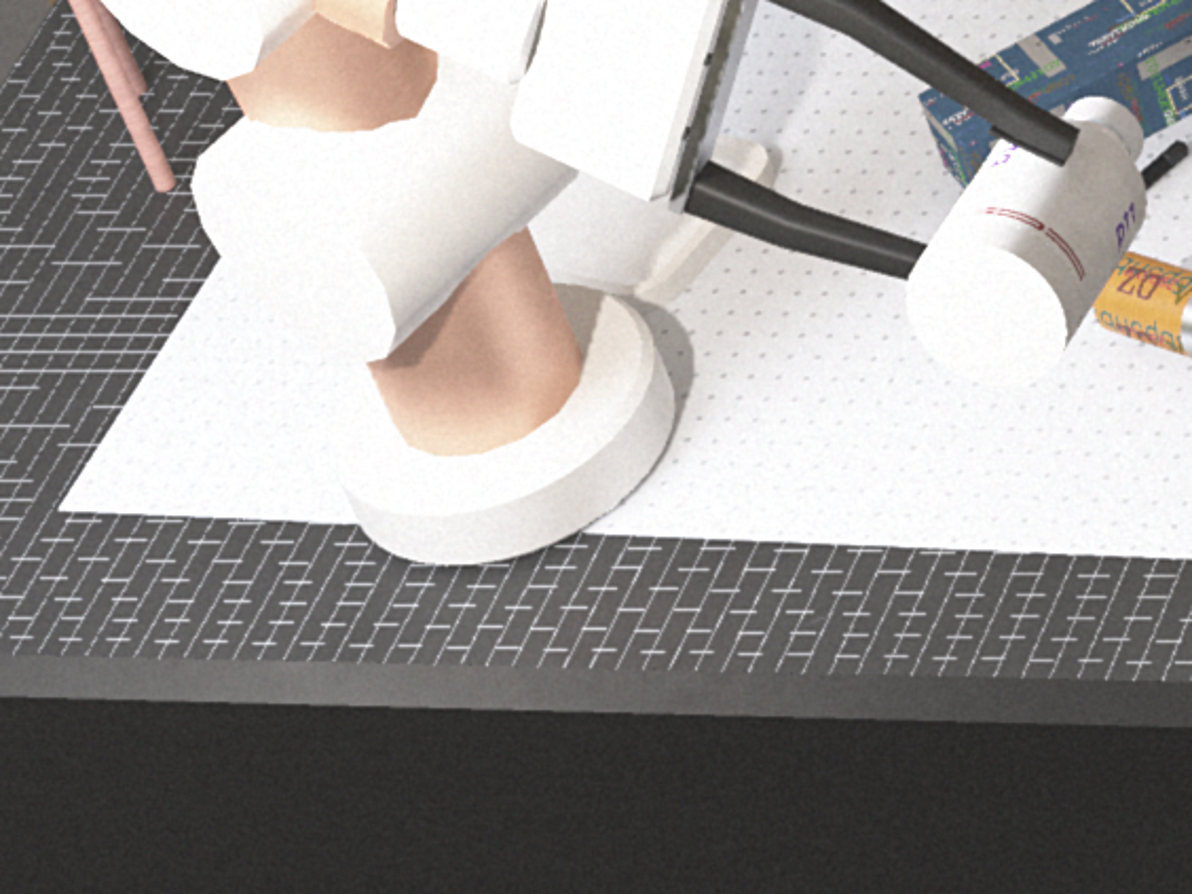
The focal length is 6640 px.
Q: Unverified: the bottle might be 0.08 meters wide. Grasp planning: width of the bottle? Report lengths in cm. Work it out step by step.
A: Distance from the camera ≈ 226.6 cm
Edge pixels: (966, 190), (1107, 284)
Size in pixels = √((1107 − 966)² + (284 − 190)²) = 169 px
Actual size = distance from the camera × size in pixels / focal length = 226.6 × 169 / 6640 = 5.8 cm
